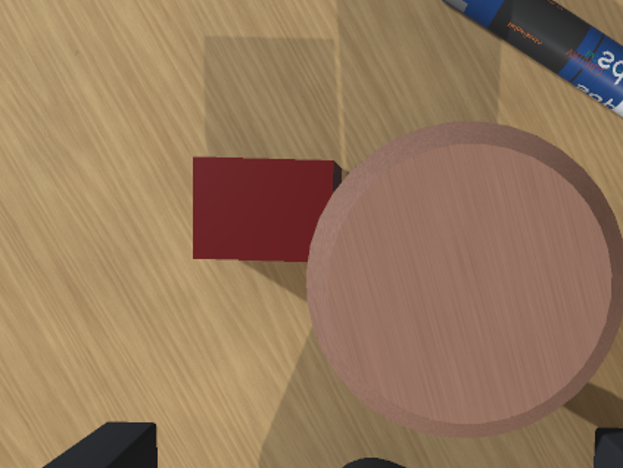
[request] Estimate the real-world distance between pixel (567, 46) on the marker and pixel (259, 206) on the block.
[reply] 11.5 centimeters.
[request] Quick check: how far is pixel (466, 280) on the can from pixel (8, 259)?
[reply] 20.8 centimeters.
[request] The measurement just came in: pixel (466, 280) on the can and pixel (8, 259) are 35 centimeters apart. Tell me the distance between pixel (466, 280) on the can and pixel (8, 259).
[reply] 35 centimeters.
